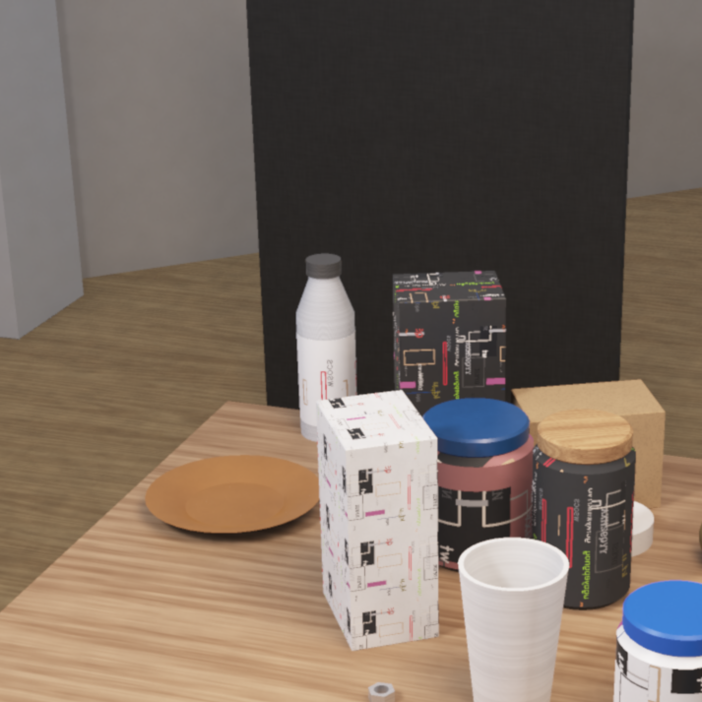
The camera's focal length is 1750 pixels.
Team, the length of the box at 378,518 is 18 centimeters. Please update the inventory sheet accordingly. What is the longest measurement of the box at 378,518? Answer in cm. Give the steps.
Physical size ≈ 18.0 cm (as stated)
So the length is 18.0 cm.
